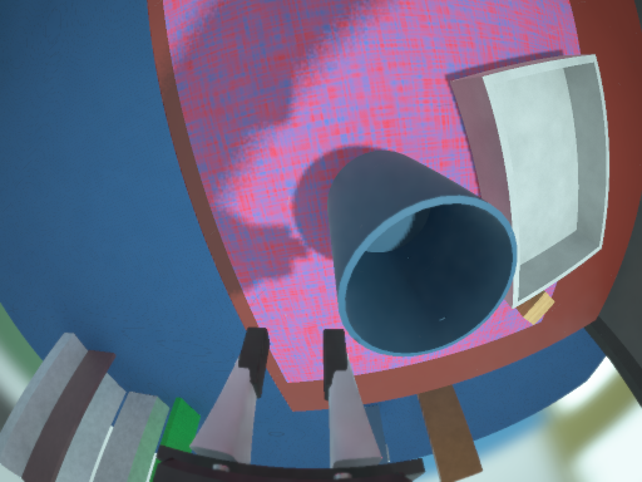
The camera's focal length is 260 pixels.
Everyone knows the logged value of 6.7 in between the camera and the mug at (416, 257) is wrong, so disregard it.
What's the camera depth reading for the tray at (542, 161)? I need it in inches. Around 7 in.
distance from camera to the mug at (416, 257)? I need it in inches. Around 7.5 in.
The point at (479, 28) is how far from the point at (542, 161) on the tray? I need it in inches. Around 5.2 in.
